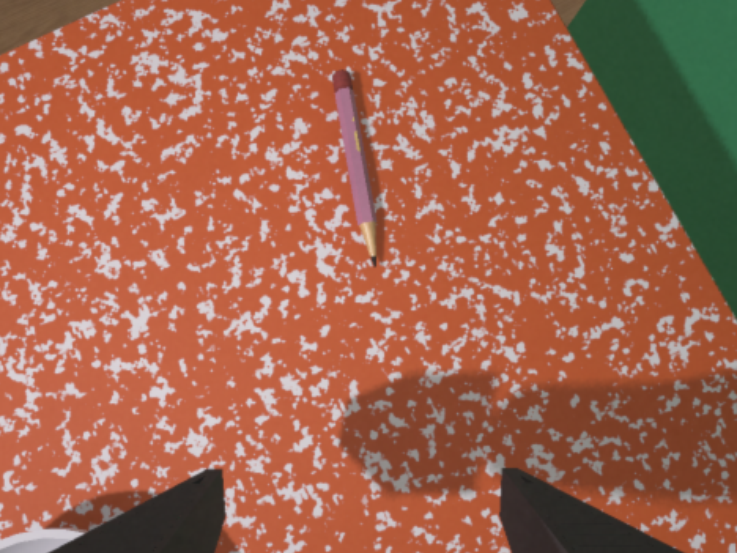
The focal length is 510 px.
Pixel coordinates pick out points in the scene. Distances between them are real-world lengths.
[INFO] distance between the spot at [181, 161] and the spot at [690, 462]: 251 millimeters
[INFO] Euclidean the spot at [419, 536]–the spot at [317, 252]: 125 millimeters
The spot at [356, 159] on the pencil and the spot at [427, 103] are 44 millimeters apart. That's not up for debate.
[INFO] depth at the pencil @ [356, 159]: 219 millimeters
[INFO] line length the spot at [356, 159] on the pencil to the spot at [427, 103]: 44 millimeters
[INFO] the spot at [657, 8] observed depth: 452 millimeters
